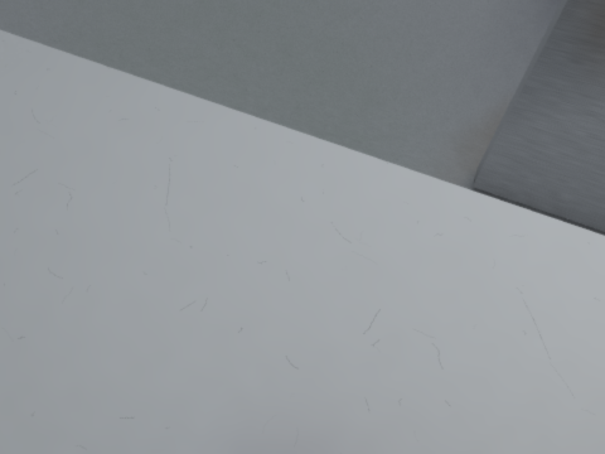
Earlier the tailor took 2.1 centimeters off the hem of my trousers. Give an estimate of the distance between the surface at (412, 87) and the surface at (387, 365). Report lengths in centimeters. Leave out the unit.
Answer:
159.1
